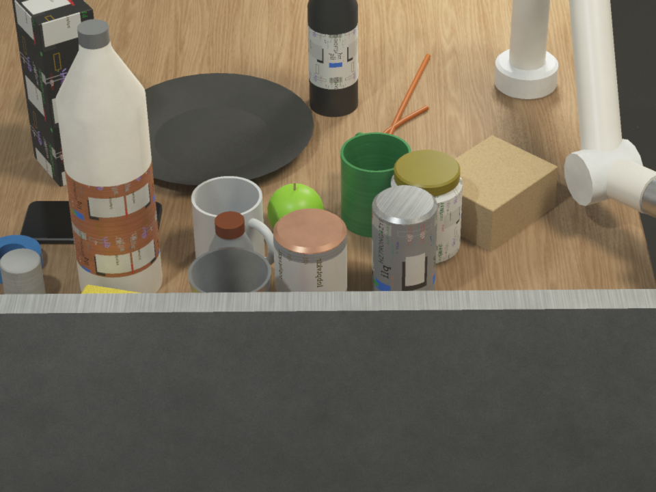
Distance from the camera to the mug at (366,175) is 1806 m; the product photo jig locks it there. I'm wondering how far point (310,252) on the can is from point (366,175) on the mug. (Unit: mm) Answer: 177 millimetres
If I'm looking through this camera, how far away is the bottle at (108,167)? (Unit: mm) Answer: 1657 millimetres
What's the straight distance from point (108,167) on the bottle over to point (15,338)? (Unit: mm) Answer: 557 millimetres
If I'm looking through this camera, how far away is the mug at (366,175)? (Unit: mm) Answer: 1806 m can't be right. It looks like about 1806 millimetres.
